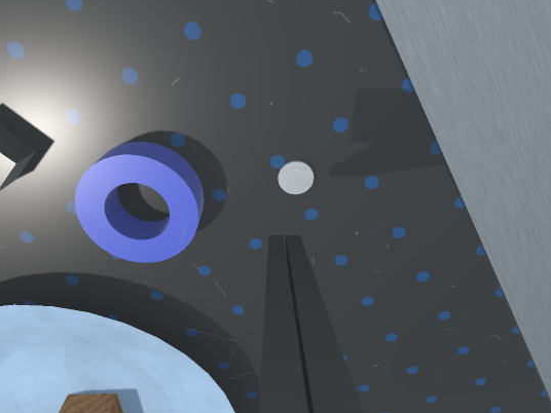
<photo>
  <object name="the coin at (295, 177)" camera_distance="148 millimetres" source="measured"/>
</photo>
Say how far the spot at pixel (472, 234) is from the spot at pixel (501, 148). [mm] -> 663 millimetres
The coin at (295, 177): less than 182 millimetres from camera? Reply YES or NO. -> YES
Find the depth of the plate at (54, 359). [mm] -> 189 millimetres
